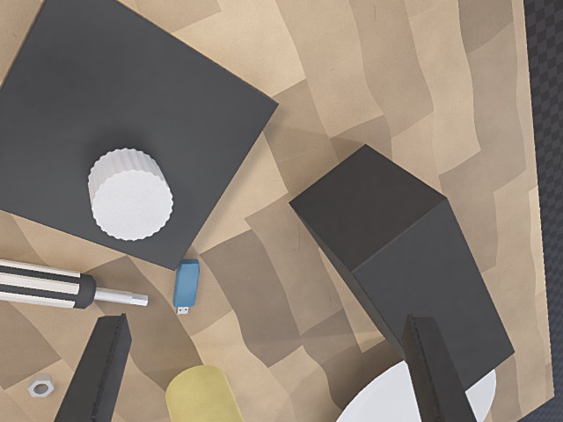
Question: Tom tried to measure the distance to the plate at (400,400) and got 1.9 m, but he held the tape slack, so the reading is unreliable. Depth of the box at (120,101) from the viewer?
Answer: around 0.244 m

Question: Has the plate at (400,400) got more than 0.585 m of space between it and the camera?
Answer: no

